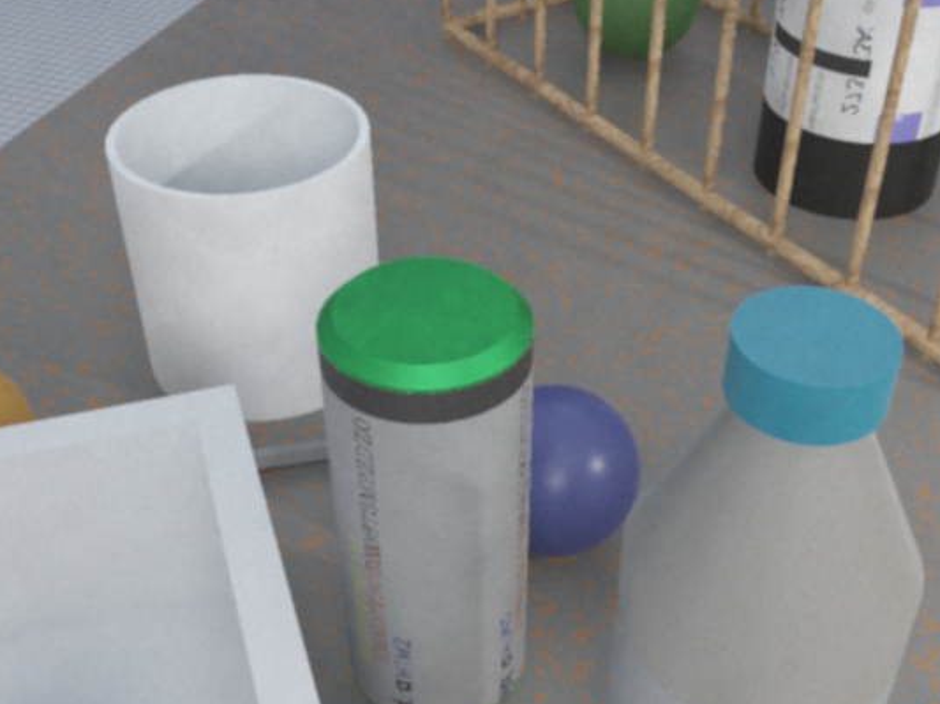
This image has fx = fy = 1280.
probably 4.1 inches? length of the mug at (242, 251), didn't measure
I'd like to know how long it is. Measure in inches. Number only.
5.2
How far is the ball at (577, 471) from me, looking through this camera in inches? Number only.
15.5
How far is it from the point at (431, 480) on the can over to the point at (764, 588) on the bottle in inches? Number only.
4
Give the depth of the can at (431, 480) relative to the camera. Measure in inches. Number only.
12.2
